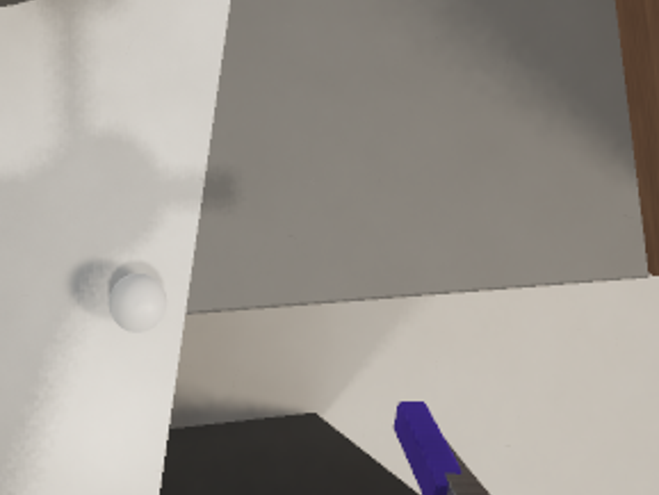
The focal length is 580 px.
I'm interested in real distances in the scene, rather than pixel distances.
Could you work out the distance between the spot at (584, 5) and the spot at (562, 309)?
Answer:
About 94 cm.
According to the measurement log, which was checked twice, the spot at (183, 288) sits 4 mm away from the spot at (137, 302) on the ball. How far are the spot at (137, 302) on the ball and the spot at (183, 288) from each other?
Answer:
About 4 cm, going by the photo. Is 4 mm a typo?
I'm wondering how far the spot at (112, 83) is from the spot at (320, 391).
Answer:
About 87 cm.
